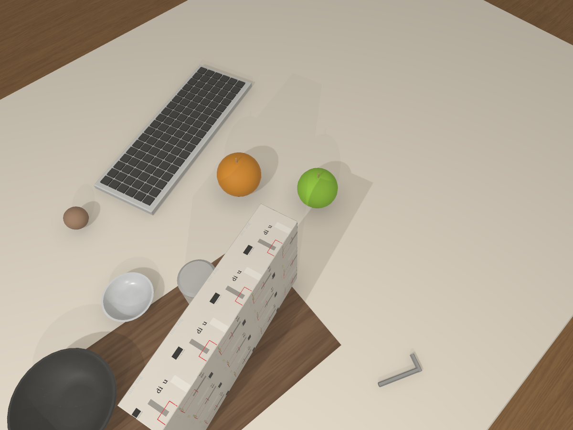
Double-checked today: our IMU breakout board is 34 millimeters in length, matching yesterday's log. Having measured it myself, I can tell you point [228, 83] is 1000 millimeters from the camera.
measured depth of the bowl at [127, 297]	751 millimeters
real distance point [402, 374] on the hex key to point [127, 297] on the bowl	483 millimeters
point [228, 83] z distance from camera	1000 millimeters
